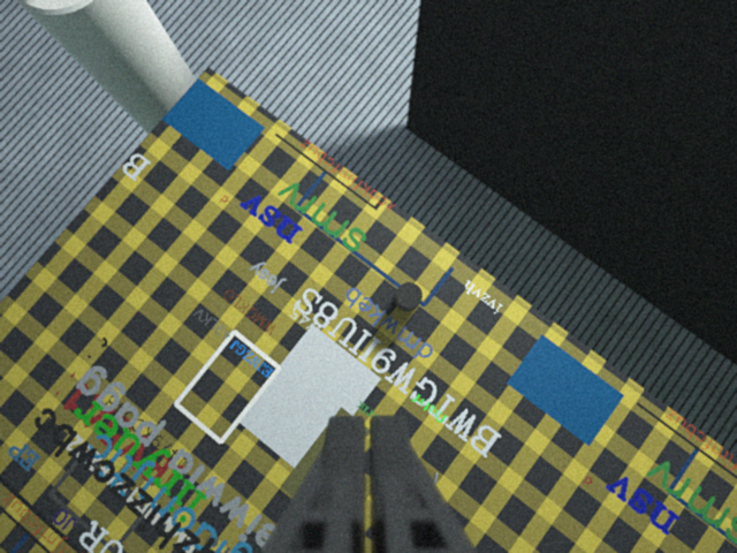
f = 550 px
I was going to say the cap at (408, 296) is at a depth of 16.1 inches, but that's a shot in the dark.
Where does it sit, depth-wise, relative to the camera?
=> Looks like 15.5 inches.
